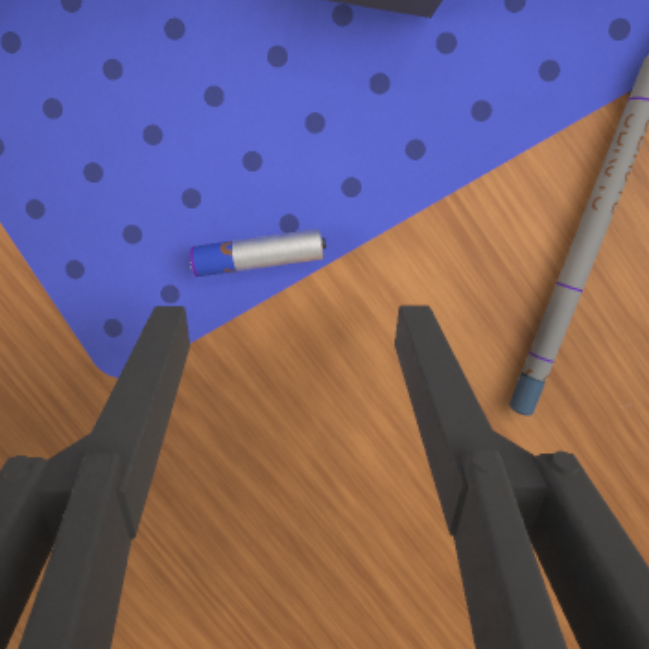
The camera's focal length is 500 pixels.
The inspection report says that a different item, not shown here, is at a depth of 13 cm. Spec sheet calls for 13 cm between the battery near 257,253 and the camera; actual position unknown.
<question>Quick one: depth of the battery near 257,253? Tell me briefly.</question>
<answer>The camera is 16 cm from the battery near 257,253.</answer>
